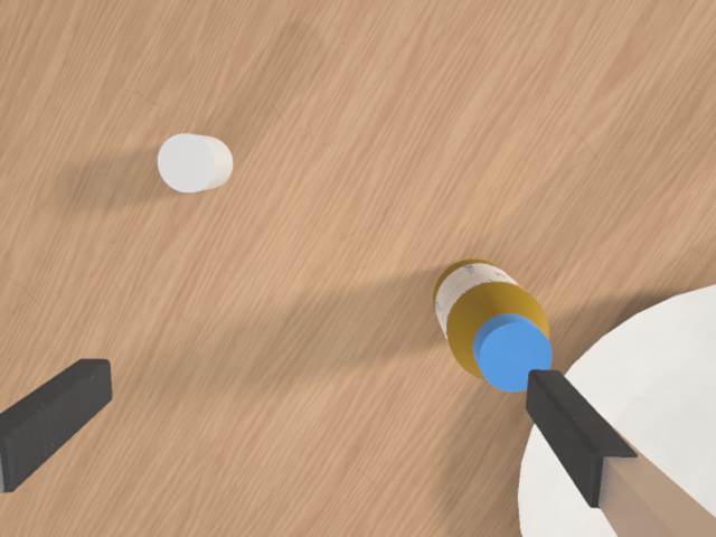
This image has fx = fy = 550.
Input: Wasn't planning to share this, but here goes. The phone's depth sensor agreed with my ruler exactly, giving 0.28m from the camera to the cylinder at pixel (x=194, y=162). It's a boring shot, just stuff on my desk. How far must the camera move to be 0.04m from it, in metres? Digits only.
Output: 0.24
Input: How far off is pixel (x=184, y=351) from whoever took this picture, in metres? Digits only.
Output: 0.339
